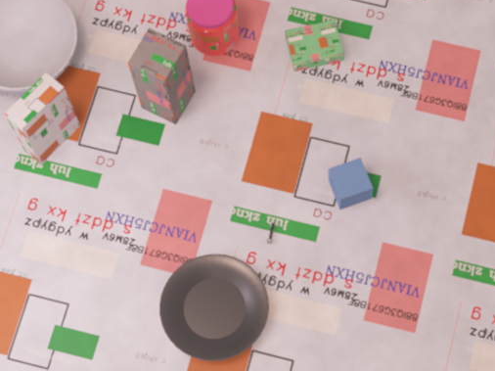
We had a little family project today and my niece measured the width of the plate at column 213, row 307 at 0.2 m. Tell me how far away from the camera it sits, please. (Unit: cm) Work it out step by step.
Actual span ≈ 20.0 cm (given)
Opposite edges: (159, 307), (268, 307)
Apparent span = 268 - 159 = 109 px
Focal length ≈ 1450 px
Depth = focal length * actual span / apparent span = 1450 * 20.0 / 109 = 266.1 cm
